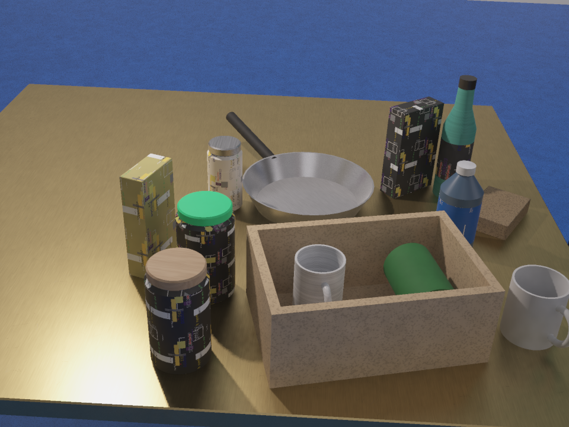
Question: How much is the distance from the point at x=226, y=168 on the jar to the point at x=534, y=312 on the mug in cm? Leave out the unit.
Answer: 55.1

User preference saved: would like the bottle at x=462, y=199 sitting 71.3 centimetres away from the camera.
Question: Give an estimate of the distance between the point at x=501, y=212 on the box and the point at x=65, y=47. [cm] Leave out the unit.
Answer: 331.8

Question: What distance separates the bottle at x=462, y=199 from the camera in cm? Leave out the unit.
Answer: 111.3

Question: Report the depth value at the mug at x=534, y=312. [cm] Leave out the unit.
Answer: 93.7

